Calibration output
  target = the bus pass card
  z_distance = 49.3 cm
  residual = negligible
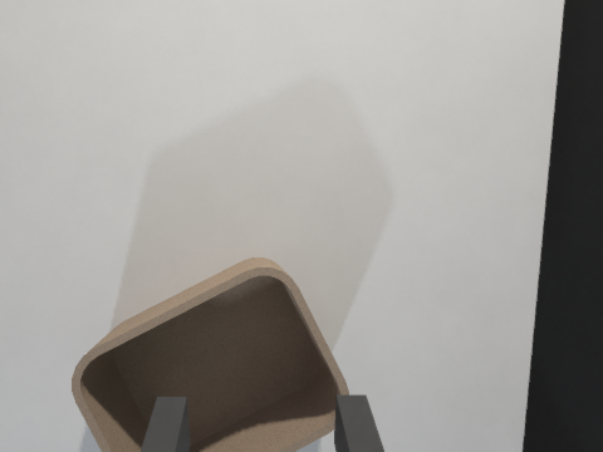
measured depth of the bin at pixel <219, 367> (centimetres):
29.6
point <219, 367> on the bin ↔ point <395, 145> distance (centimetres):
18.6
